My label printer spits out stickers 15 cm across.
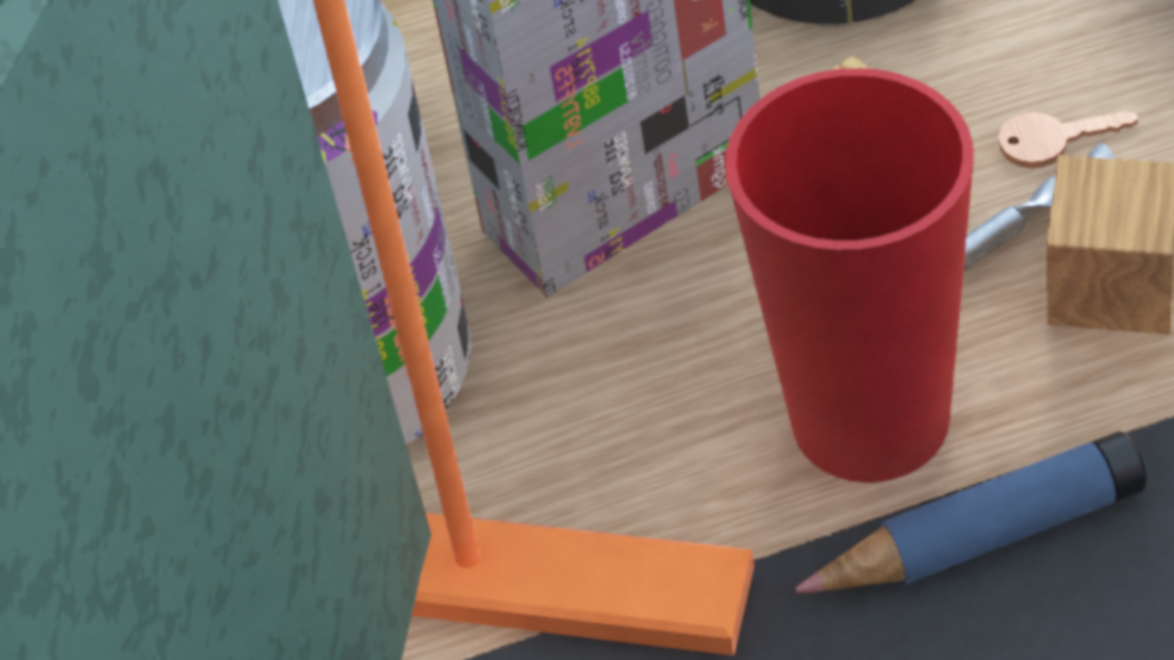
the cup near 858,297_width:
6 cm.
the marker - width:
2 cm.
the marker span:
11 cm.
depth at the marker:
79 cm.
